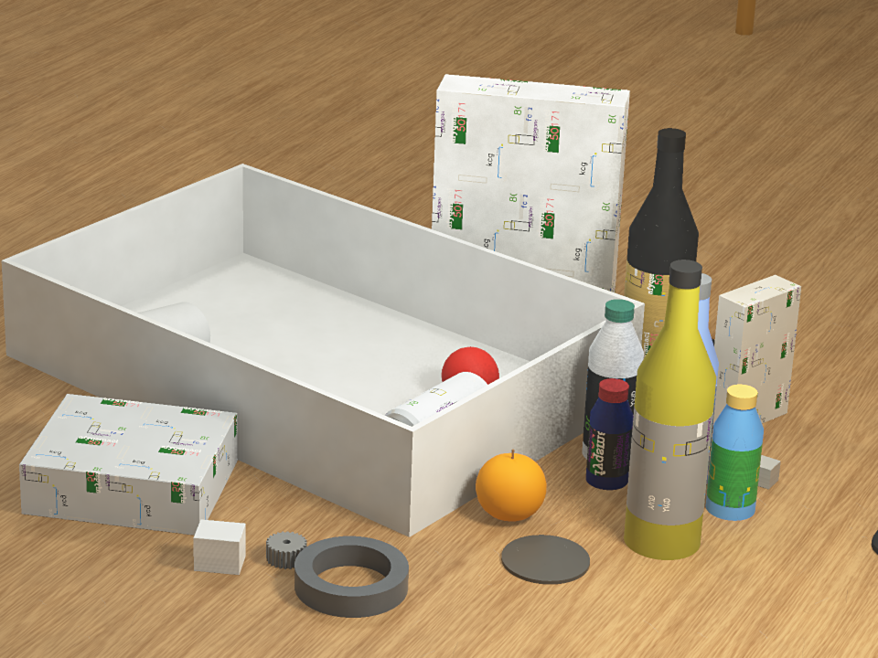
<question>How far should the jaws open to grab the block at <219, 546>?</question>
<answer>I'd estimate 0.05 meters.</answer>
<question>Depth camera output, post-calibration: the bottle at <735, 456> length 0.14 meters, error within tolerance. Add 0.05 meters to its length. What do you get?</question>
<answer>Going by the figure you gave, it's 0.19 meters.</answer>
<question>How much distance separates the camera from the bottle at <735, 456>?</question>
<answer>Depth: 2.32 meters.</answer>
